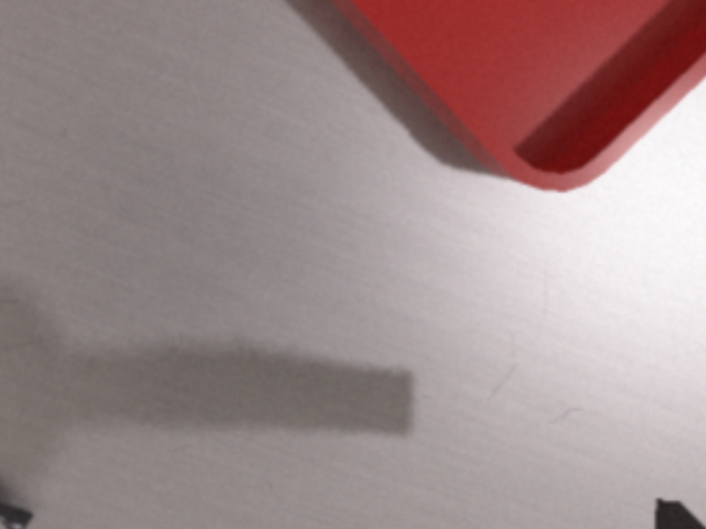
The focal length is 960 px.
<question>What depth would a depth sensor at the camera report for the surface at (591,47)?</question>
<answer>Relative to the camera, the surface at (591,47) sits at a depth of 7 in.</answer>
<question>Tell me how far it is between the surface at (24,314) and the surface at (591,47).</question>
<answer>In the real scene, the surface at (24,314) and the surface at (591,47) are separated by 4 in, point to point.</answer>
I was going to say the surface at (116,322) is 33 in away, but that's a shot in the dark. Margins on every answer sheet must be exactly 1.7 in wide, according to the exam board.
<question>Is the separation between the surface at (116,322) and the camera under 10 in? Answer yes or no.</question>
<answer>yes</answer>
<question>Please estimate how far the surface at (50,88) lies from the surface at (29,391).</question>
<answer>In the real scene, the surface at (50,88) and the surface at (29,391) are separated by 2 in, point to point.</answer>
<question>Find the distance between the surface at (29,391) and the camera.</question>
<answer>The depth of the surface at (29,391) is 7 in.</answer>
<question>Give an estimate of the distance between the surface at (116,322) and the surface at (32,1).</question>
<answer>Measured point to point, the surface at (116,322) and the surface at (32,1) are 2 in apart.</answer>
